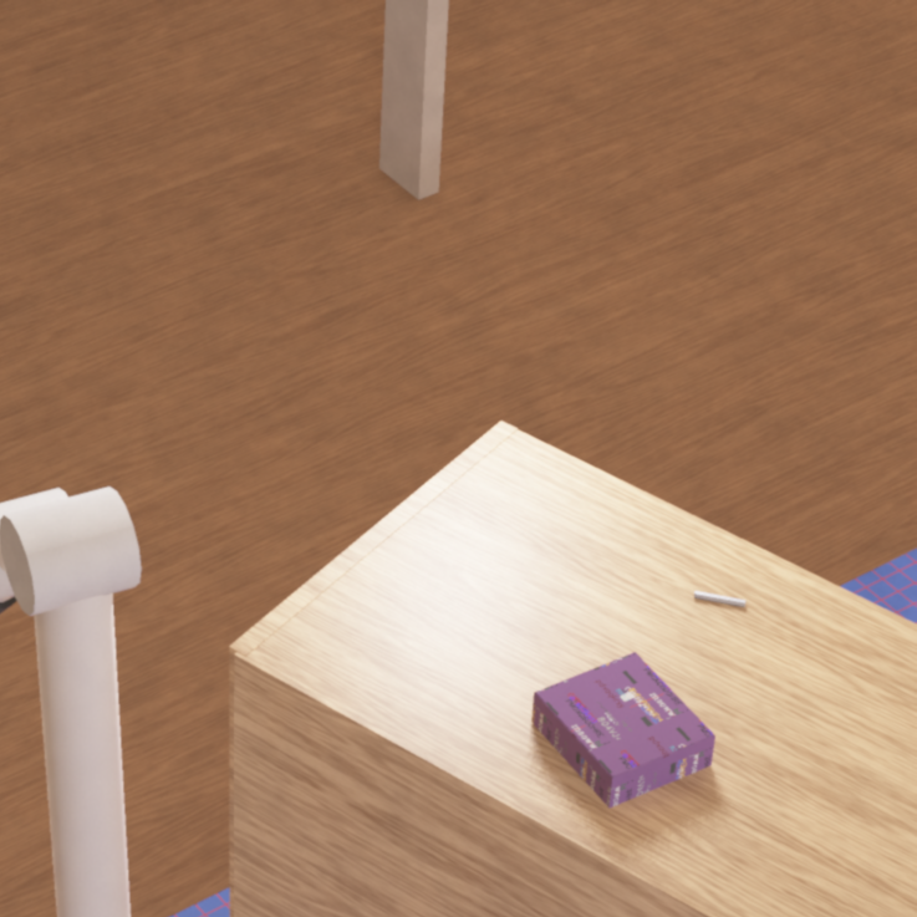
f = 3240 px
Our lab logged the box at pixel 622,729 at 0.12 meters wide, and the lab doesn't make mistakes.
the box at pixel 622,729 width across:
0.12 meters
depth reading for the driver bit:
2.79 meters
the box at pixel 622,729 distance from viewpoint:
2.62 meters
